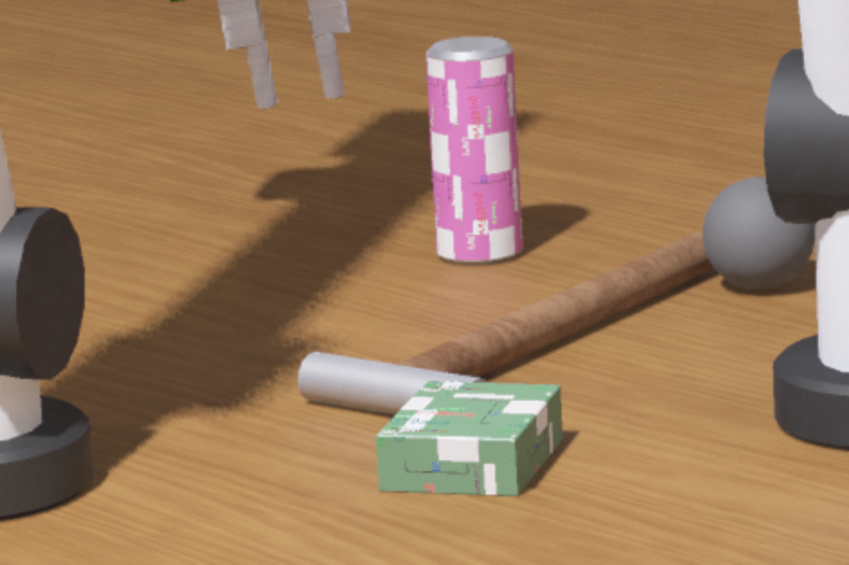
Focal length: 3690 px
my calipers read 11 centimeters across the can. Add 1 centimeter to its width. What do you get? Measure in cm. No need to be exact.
Going by the figure you gave, it's 12 centimeters.
